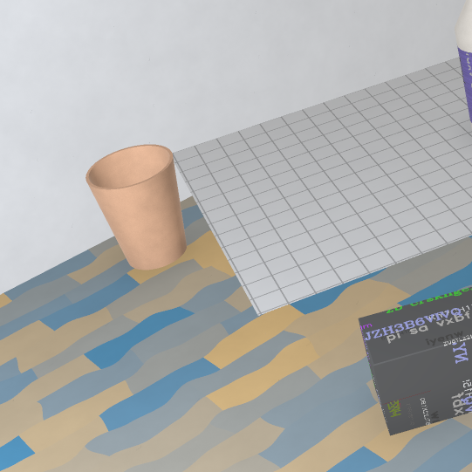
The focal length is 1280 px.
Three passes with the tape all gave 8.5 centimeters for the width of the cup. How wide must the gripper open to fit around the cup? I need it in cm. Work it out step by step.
Physical span = 8.5 cm, as given
So the width is 8.5 cm.
